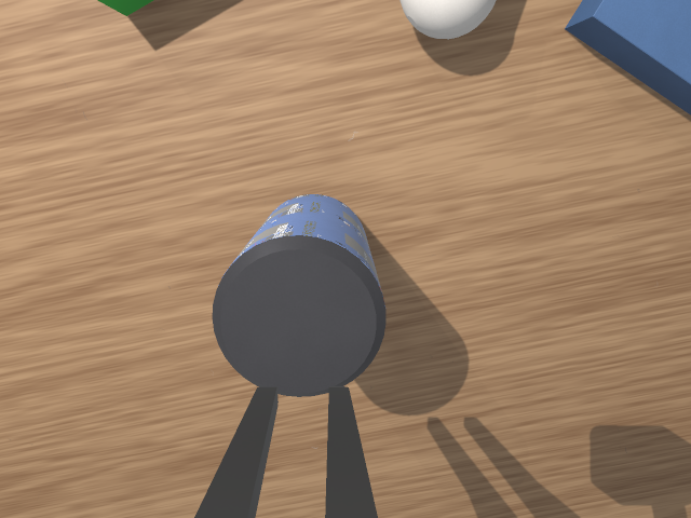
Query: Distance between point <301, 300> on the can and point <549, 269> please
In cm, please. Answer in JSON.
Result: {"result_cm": 19.5}
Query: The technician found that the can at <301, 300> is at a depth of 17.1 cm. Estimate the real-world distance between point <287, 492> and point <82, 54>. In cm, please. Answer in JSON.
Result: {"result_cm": 32.3}
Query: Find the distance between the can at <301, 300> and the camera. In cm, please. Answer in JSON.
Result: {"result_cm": 17.1}
